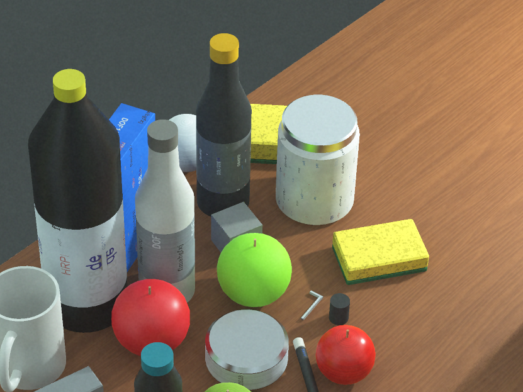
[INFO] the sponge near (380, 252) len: 0.1 meters
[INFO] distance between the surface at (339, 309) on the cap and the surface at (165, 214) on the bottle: 0.22 meters
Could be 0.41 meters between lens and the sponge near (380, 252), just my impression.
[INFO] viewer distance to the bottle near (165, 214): 1.61 meters
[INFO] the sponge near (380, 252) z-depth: 1.74 meters
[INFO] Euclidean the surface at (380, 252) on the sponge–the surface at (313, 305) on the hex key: 0.1 meters
